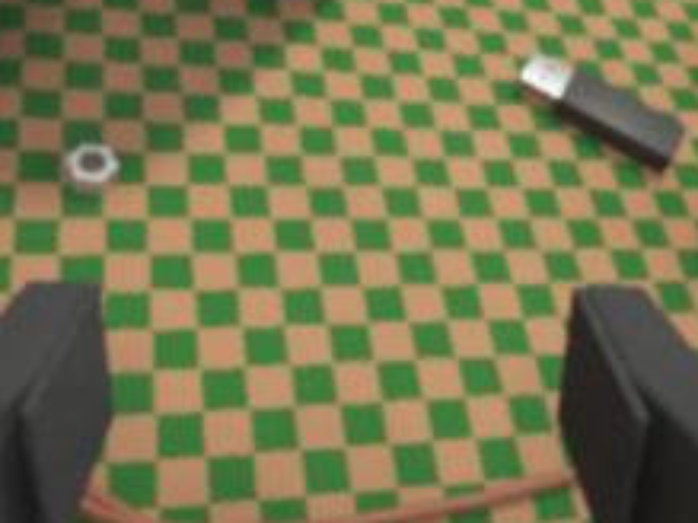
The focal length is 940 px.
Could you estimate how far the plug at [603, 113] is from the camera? Approximately 9.9 inches
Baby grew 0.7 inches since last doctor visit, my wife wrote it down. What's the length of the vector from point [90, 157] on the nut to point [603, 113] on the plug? Approximately 5.3 inches
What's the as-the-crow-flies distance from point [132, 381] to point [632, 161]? Approximately 5.8 inches
